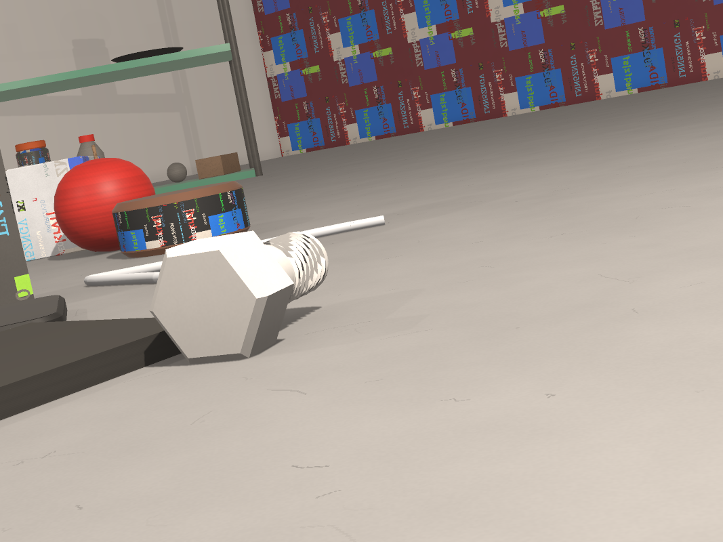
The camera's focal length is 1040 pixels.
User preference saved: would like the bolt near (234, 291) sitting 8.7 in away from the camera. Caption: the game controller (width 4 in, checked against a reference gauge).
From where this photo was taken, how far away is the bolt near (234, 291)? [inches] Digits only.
10.4
